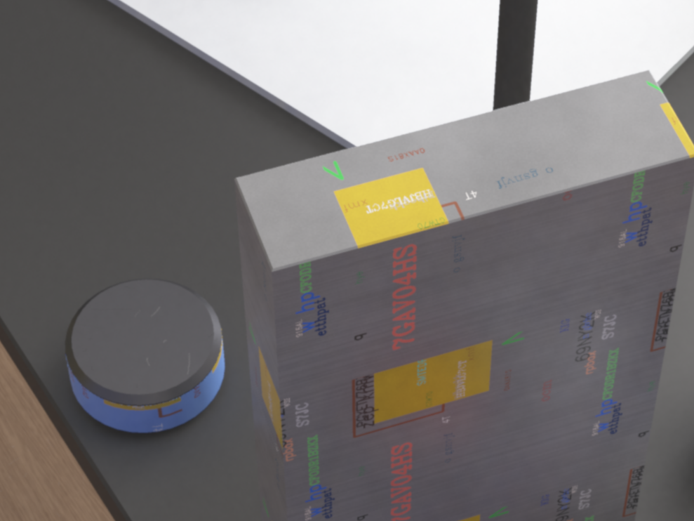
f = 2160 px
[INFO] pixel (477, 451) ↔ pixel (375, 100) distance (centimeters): 34.5
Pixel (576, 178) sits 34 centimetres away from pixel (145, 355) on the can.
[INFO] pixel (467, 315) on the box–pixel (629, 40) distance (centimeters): 44.5
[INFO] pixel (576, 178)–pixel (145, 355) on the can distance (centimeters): 34
